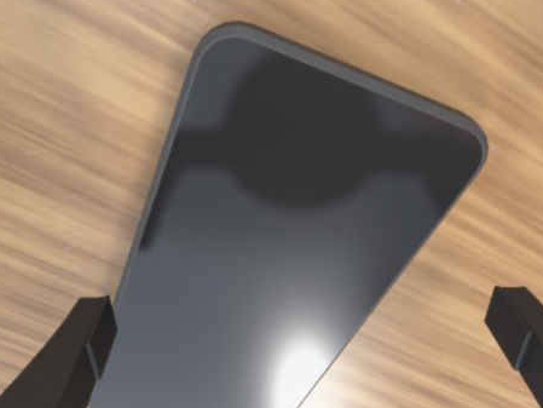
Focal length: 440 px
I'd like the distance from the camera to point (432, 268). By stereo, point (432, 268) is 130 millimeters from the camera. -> It's 130 millimeters away.
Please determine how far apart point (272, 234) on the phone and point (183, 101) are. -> It comes to 41 millimeters.
